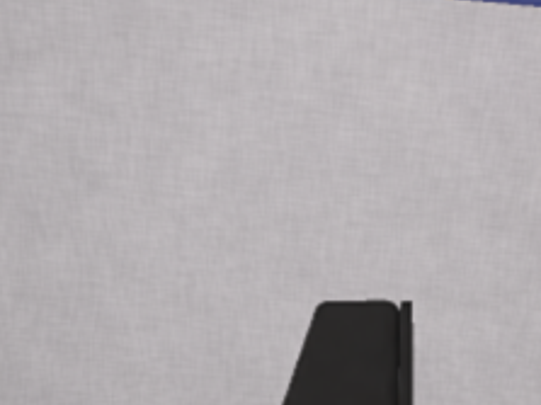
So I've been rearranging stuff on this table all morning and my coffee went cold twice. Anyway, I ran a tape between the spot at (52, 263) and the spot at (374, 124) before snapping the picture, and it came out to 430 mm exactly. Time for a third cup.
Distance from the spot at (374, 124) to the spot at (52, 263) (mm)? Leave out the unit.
430

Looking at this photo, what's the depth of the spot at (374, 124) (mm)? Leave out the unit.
1184

